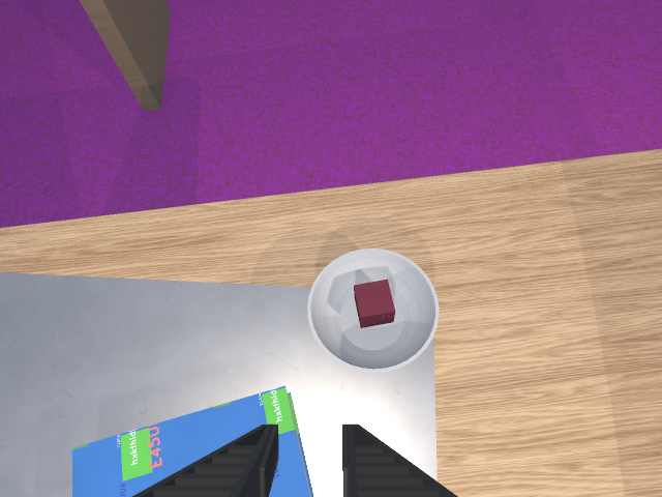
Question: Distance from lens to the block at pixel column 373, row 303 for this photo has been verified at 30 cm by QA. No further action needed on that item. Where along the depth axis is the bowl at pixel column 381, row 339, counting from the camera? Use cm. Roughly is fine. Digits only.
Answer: 31

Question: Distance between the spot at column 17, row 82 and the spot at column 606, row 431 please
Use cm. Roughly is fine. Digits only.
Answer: 169

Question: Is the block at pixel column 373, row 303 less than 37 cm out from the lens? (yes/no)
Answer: yes

